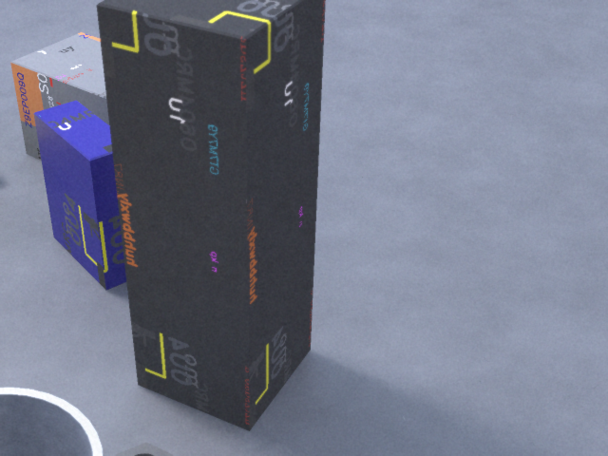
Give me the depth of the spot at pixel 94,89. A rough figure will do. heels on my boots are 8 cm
~56 cm
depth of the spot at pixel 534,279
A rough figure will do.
~53 cm
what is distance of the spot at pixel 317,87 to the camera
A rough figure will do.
~38 cm
